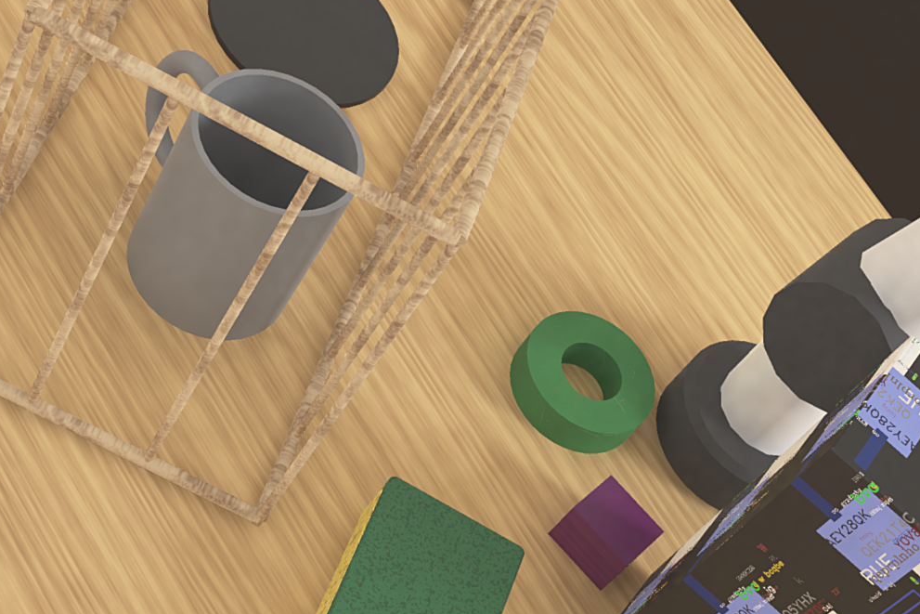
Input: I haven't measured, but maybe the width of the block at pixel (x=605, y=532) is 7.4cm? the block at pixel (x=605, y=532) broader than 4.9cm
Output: No
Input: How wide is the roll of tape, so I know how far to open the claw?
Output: My estimate is 6.6cm.
